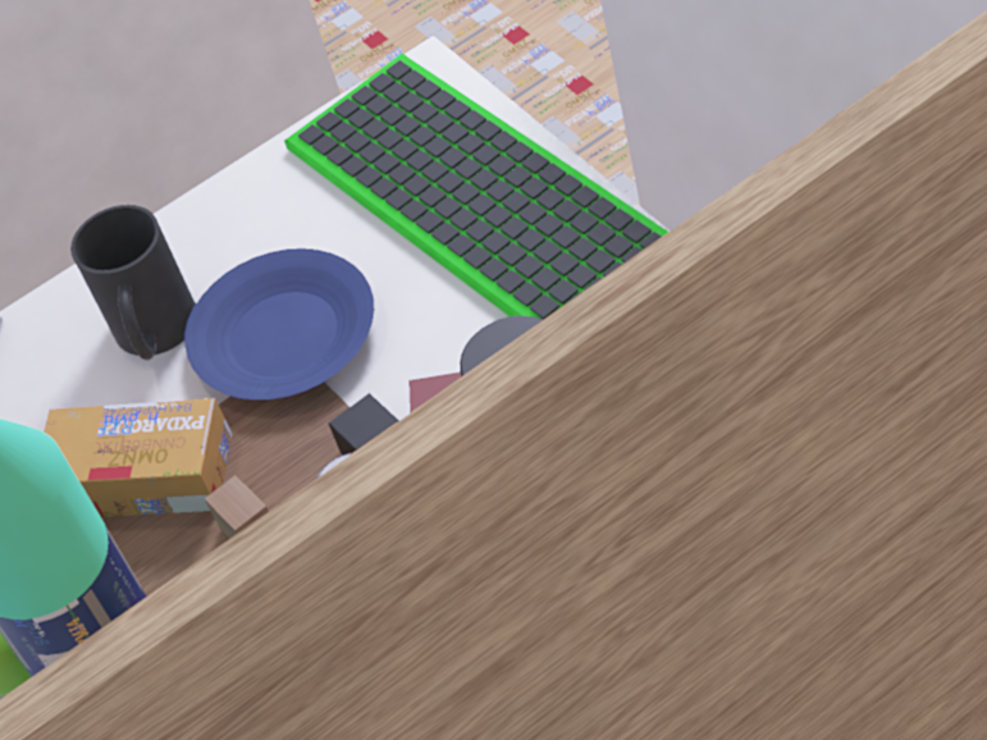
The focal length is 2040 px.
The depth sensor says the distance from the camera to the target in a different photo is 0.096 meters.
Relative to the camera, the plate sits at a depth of 1.54 meters.
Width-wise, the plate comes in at 0.15 meters.
